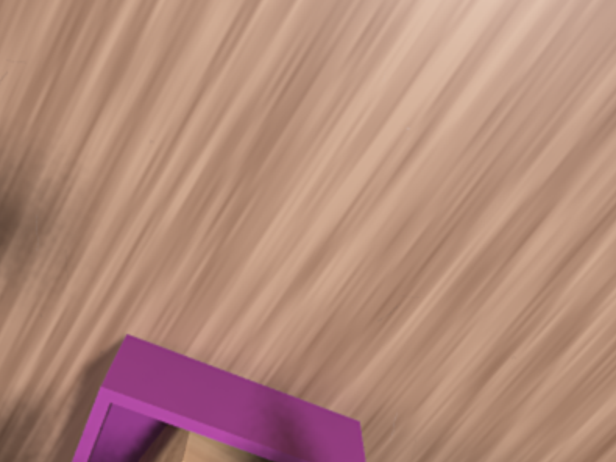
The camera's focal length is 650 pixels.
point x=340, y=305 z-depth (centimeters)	26
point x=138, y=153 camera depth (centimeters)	23
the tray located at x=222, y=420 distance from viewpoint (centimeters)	23
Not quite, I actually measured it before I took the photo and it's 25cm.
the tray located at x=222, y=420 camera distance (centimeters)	25
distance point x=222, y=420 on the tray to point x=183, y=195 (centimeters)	9
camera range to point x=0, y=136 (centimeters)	24
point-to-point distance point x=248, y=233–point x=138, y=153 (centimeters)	5
